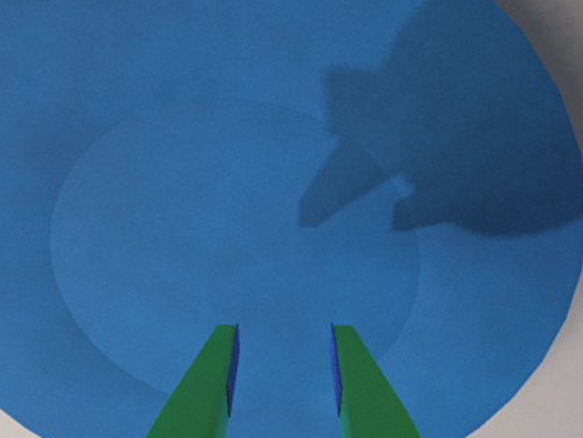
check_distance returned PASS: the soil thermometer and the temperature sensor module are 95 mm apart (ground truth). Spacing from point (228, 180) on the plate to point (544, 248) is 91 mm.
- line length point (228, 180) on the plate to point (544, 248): 91 mm
